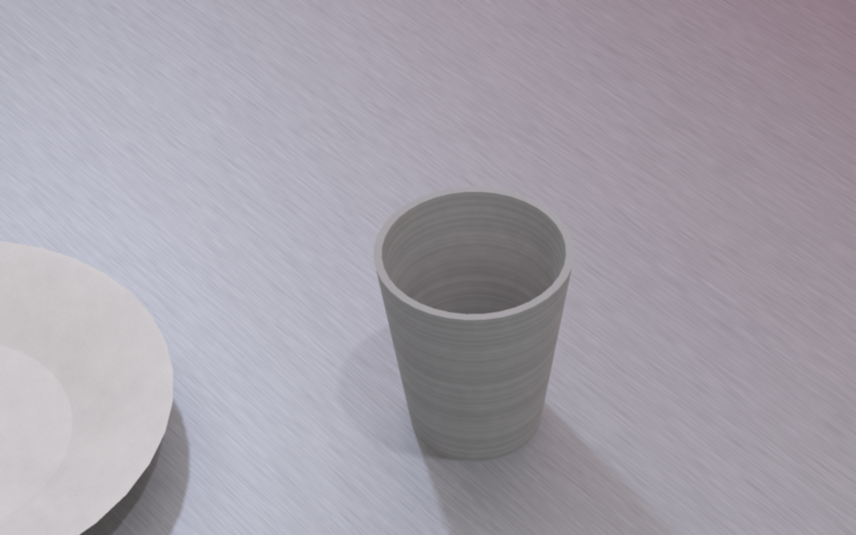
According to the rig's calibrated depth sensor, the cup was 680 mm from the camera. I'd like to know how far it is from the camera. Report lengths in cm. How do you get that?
Depth = 68.0 cm, as given
Answer: 68.0 cm
